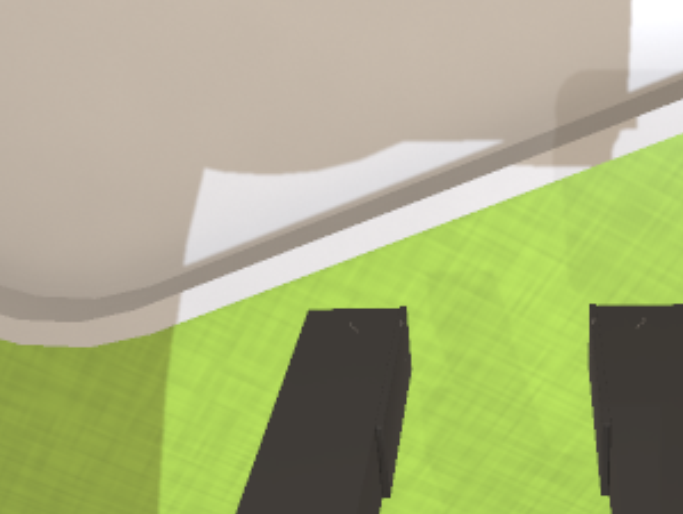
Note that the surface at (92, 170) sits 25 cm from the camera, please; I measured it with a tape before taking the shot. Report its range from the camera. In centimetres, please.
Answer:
25
